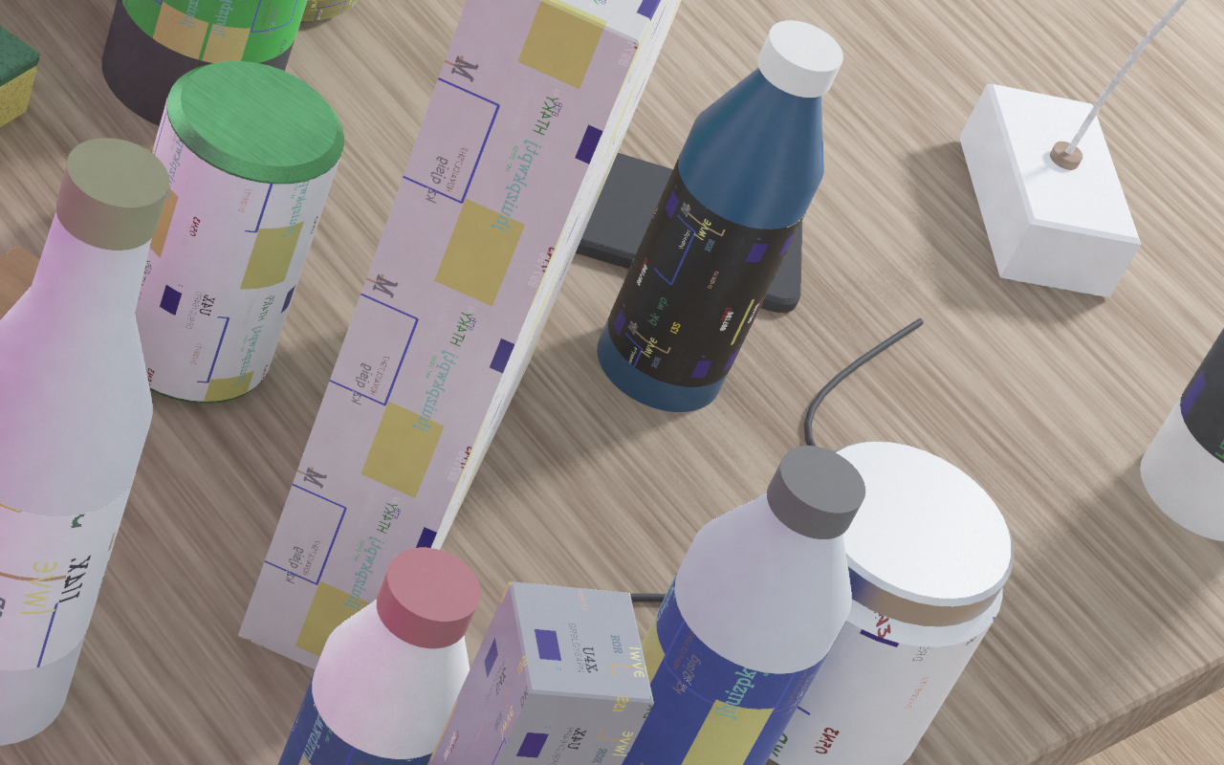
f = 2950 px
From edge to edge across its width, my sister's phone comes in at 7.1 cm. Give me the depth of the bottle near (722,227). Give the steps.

Actual span ≈ 5.4 cm
Endpoints: (666, 186), (790, 243)
Span in the image = √((790 - 666)² + (243 - 186)²) = 136 px
Depth = focal length · actual span / span in the image = 2950 · 5.4 / 136 = 117.1 cm
